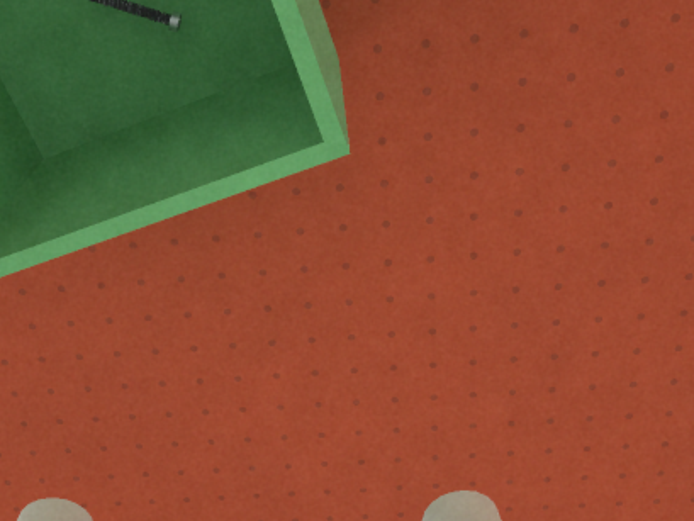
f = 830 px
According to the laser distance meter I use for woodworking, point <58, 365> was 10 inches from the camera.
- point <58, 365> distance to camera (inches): 10
